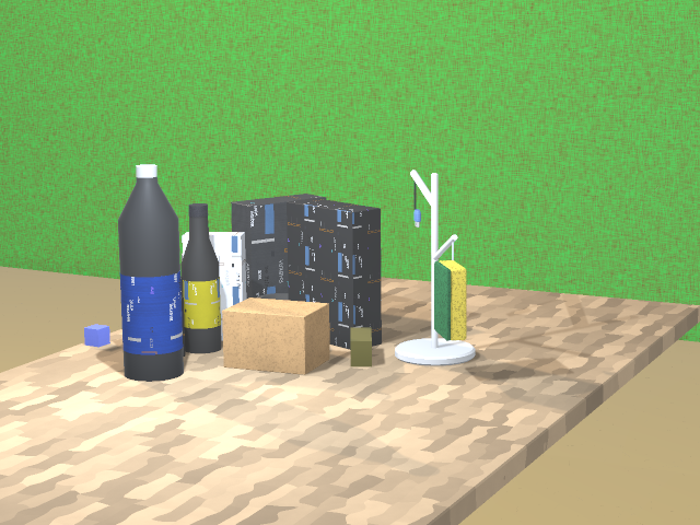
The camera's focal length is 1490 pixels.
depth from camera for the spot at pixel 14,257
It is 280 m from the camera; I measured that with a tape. Roughly 6.72 m. The 280 m figure must have the wrong number or unit.
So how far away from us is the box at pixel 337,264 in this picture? 2.34 m
